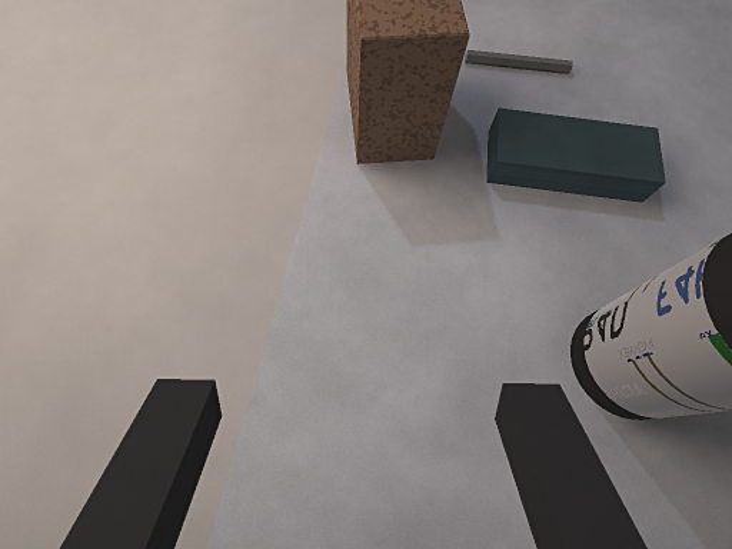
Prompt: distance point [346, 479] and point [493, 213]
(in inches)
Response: ~6.5 inches

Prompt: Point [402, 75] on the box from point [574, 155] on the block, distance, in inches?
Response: ~4.5 inches

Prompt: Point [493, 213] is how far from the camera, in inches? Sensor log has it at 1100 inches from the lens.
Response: About 10.5 inches, going by the photo. Is 1100 inches a typo?

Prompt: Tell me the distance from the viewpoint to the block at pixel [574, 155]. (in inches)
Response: ~10.1 inches

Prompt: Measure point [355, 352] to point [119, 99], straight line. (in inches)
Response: ~8.7 inches

